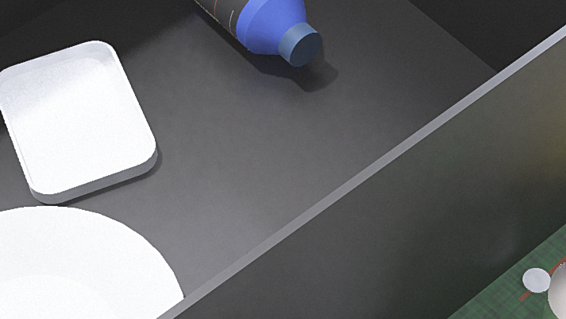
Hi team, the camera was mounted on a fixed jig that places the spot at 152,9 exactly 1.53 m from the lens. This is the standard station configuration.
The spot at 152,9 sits 1.53 m from the camera.
